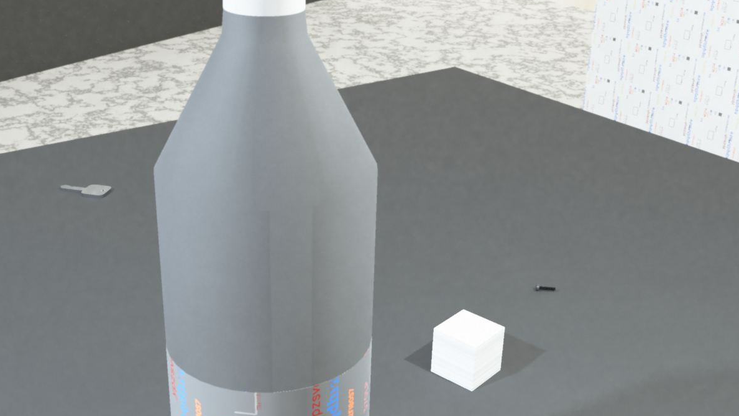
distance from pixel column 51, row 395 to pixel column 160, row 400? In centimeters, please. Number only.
7.2

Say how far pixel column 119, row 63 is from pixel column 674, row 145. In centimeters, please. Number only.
370.3

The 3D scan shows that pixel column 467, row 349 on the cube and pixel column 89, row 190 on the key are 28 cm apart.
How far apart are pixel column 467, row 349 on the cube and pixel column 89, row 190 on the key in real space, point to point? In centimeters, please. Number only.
28

